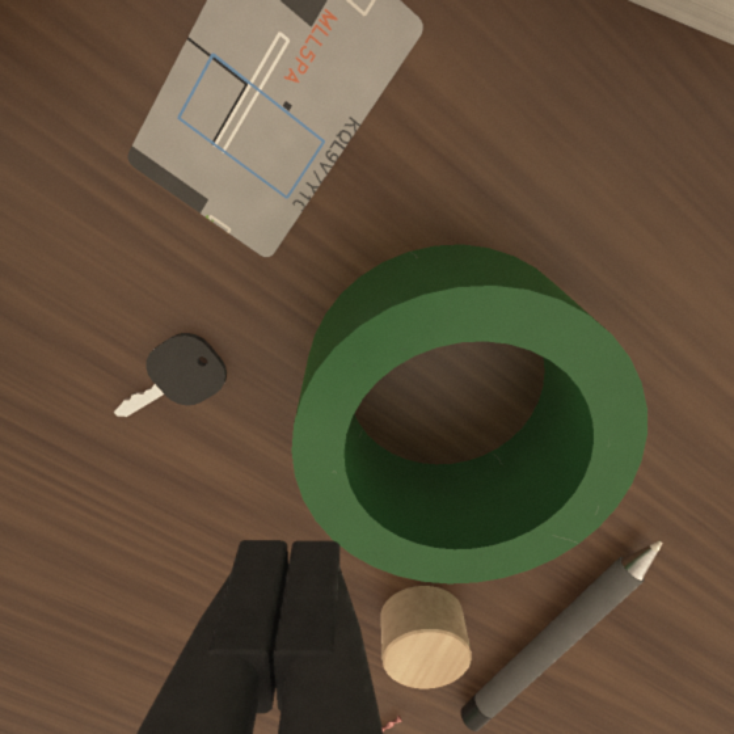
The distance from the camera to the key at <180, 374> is 20 centimeters.
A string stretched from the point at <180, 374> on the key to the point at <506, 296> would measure 12.4 centimeters.
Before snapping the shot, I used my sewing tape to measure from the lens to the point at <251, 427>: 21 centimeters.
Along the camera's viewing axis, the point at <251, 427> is 21 centimeters out.
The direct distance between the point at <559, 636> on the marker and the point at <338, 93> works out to 24.6 centimeters.
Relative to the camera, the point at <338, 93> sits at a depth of 15.9 centimeters.
